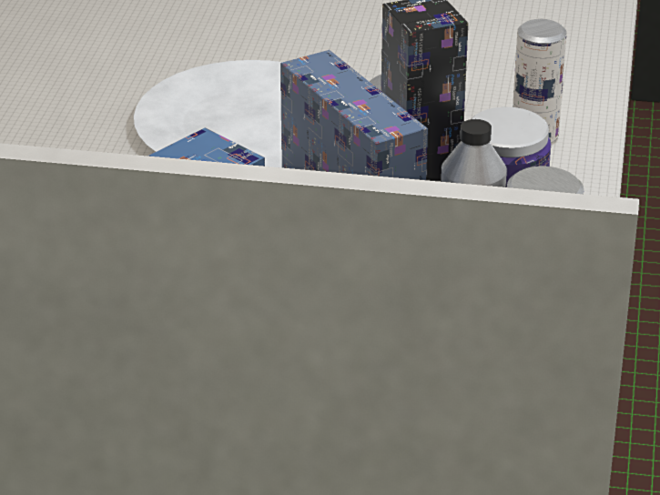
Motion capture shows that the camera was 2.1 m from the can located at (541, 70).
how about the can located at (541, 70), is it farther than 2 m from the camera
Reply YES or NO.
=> YES
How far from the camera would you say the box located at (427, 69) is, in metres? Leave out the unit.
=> 2
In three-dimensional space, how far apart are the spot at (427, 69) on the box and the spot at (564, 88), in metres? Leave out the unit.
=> 0.3
